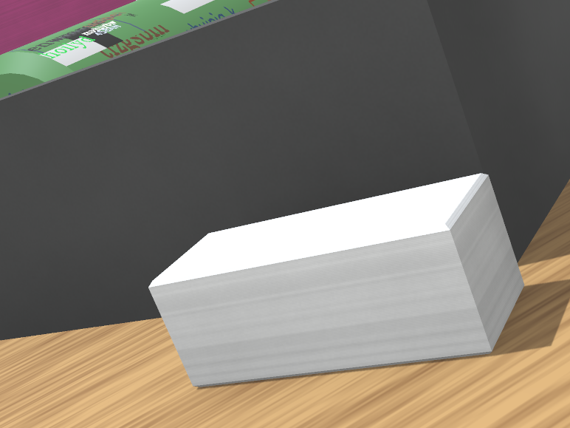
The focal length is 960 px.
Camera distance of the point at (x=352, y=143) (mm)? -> About 230mm from the camera.
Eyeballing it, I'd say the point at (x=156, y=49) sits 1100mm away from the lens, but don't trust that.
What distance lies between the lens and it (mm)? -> Close to 246mm.
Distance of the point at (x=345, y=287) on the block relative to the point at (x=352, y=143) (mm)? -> It's about 47mm.
